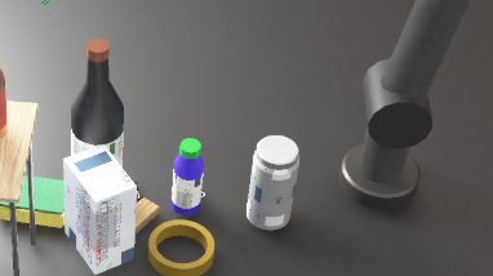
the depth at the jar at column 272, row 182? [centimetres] Around 177 centimetres
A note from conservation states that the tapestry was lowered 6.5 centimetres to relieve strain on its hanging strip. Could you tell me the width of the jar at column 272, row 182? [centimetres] Around 6 centimetres
